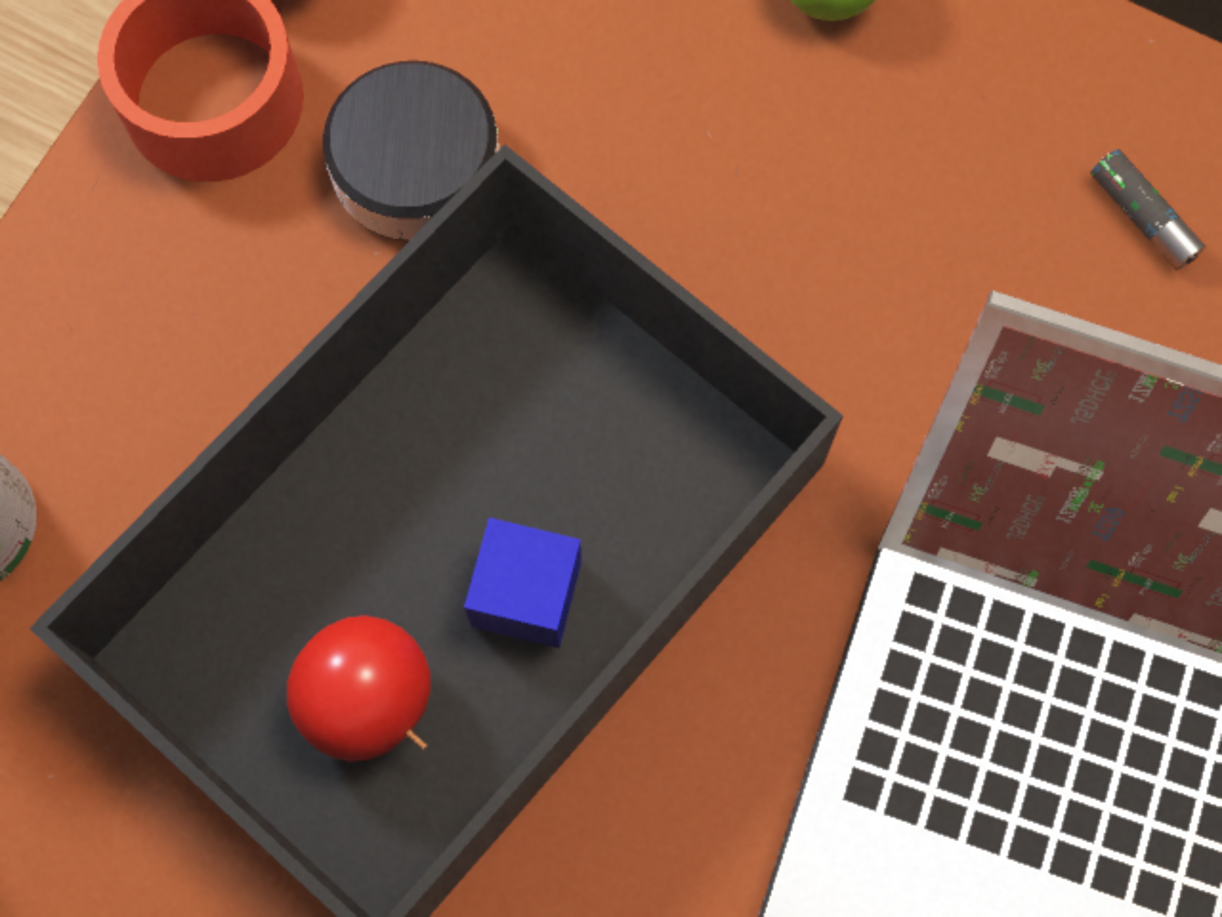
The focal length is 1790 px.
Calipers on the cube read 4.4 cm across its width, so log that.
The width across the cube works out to 4.4 cm.
